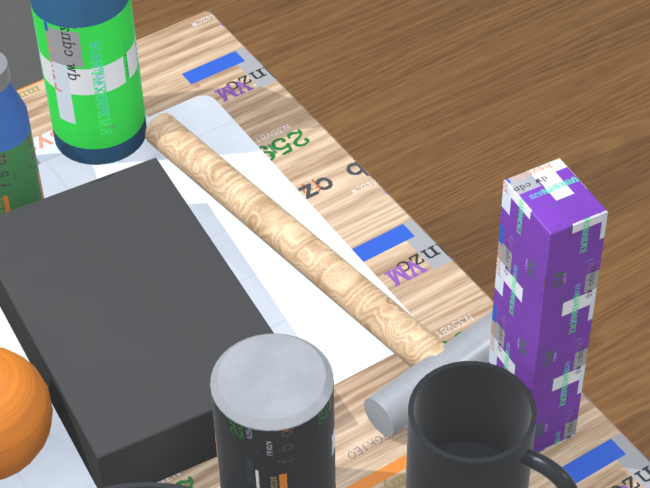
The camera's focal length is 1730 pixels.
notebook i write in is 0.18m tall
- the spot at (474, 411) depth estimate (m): 1.02
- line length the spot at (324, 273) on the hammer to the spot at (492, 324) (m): 0.14
